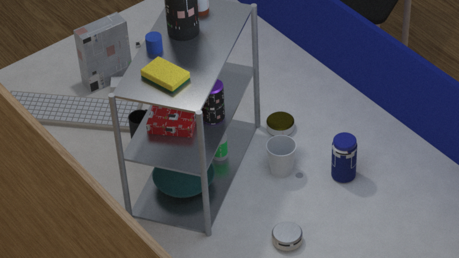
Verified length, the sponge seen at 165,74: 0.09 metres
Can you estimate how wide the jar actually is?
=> about 0.05 metres
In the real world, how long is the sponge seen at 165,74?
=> 0.09 metres
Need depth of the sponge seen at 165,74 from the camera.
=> about 2.3 metres
